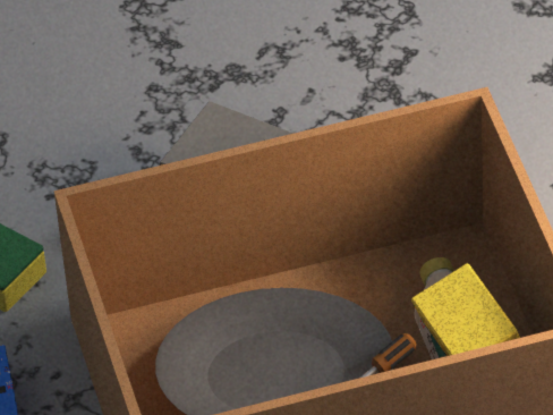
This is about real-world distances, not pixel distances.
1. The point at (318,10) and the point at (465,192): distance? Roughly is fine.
0.3 m
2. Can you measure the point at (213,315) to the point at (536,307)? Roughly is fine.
0.3 m
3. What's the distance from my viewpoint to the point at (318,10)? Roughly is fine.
3.9 m
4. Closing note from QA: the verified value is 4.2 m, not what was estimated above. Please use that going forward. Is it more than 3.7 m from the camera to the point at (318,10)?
Yes
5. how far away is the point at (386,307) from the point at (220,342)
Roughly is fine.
0.2 m
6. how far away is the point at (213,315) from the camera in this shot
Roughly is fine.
3.9 m
